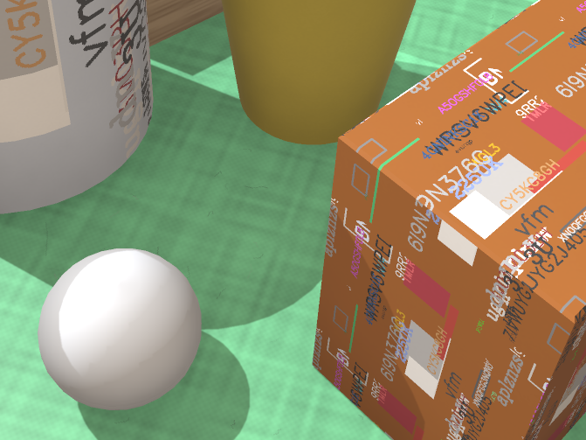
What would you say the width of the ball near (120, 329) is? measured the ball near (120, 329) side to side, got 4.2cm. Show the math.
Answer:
Real span: about 4.2 cm (from the question)
No estimate is needed, so the answer is 4.2 cm.
